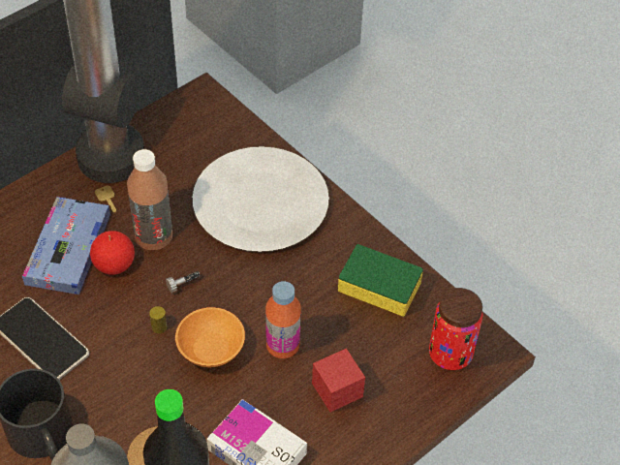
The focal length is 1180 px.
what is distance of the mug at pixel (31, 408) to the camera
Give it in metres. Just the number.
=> 1.62
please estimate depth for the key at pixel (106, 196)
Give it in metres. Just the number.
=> 1.86
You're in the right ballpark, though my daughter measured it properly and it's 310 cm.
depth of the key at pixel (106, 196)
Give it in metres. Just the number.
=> 3.1
